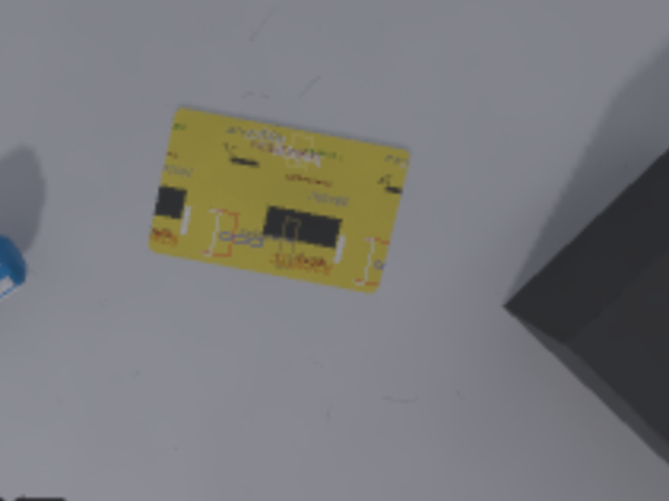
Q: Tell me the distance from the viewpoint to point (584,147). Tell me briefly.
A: Close to 36.3 centimeters.
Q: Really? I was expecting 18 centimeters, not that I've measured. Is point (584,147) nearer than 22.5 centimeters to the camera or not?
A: no
